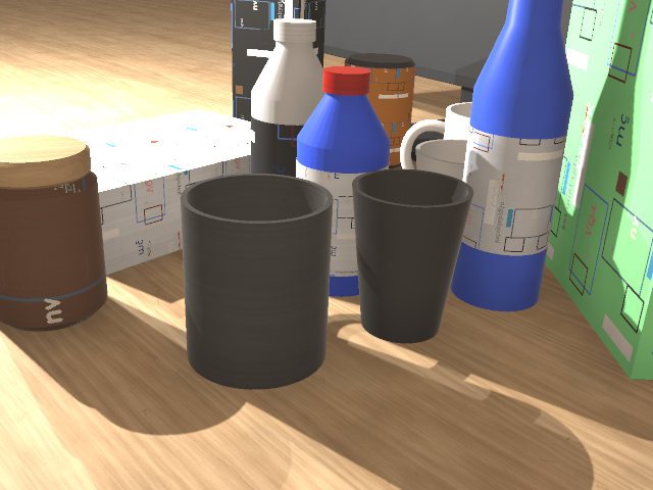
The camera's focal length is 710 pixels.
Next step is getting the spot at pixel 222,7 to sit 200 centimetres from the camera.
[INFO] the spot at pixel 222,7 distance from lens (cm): 246
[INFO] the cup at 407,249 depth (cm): 39
